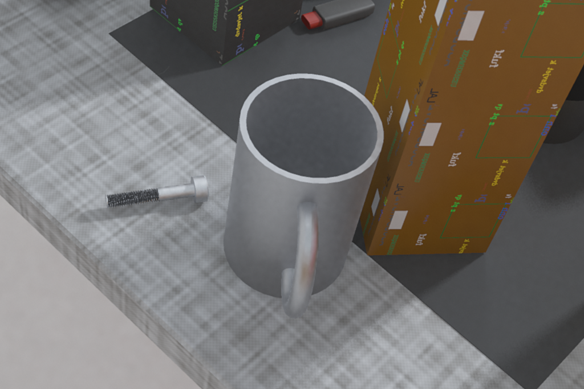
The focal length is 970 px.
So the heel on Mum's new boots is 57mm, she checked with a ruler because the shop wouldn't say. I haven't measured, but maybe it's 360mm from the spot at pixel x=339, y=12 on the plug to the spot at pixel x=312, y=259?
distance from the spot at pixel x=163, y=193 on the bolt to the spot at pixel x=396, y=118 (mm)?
Roughly 140mm.
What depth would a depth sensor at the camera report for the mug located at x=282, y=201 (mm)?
Roughly 451mm.
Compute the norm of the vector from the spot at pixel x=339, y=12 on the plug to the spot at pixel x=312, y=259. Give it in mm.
Roughly 259mm.
